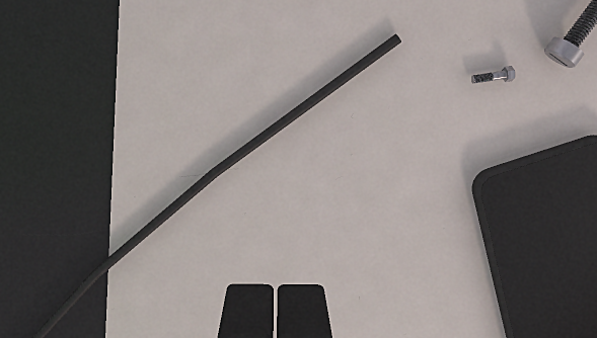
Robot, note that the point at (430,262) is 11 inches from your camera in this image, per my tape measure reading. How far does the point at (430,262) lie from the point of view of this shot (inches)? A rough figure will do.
11 inches.

